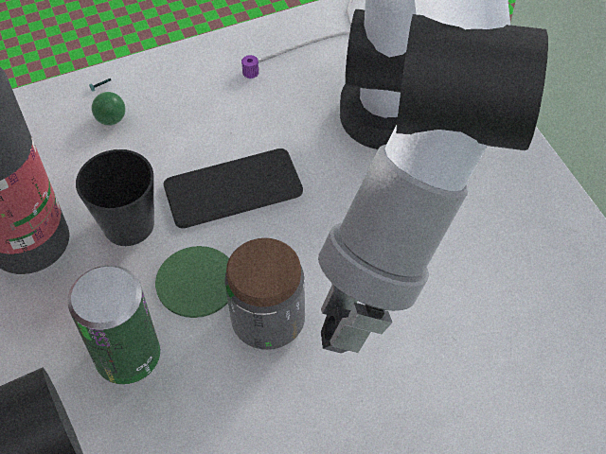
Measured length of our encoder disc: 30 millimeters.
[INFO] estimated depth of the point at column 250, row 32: 1147 millimeters
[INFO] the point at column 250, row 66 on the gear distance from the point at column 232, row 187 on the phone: 180 millimeters
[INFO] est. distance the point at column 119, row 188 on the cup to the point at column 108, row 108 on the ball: 118 millimeters
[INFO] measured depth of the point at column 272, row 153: 1018 millimeters
